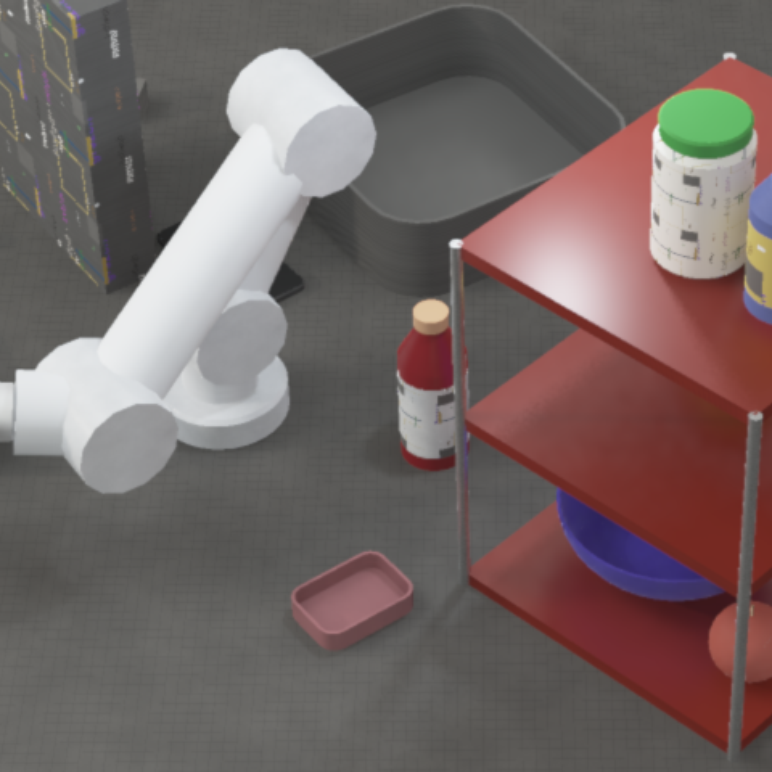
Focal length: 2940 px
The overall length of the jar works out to 0.14 metres.
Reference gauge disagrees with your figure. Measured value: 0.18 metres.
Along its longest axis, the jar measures 0.18 metres.
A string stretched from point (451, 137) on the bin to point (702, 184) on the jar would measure 1.06 metres.
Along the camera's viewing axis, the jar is 2.72 metres out.
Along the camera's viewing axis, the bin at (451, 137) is 3.74 metres out.
